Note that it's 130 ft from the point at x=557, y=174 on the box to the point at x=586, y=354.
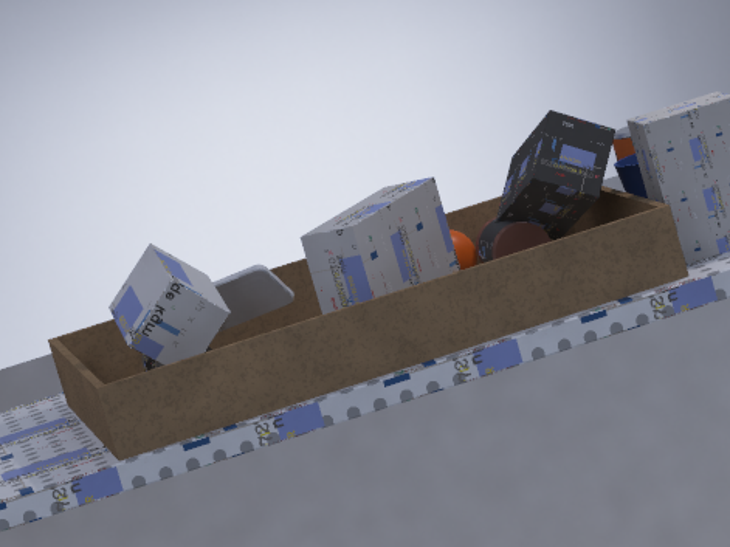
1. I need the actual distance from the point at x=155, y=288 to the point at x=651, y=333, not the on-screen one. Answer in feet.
9.9 ft
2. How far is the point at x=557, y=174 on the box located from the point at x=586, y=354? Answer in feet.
I think there's been a mix-up: it looks like 9.3 ft, not 130 ft.
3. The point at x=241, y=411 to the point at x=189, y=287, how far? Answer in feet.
0.5 ft
